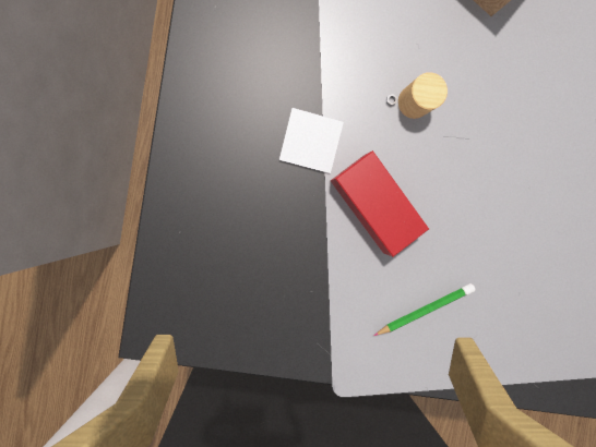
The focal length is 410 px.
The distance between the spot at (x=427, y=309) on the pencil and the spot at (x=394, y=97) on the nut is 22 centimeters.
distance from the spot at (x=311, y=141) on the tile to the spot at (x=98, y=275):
106 centimeters.
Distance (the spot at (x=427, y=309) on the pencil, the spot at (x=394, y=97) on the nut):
22 centimeters.
